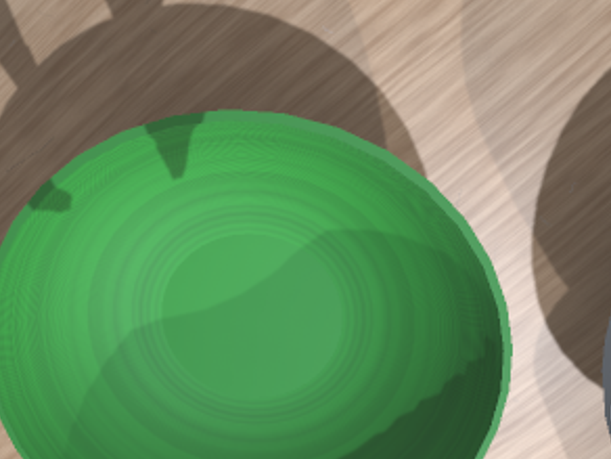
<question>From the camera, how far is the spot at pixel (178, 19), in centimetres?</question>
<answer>22.1</answer>
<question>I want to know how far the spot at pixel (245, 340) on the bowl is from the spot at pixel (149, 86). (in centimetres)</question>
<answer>10.7</answer>
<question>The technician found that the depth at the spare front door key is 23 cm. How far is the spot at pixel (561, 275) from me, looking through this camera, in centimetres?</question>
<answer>25.1</answer>
